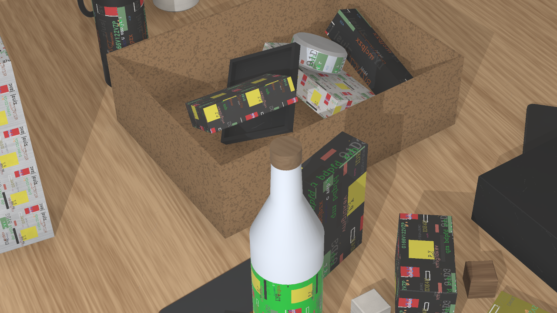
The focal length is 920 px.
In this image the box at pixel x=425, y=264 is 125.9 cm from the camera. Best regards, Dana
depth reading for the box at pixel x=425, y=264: 125.9 cm
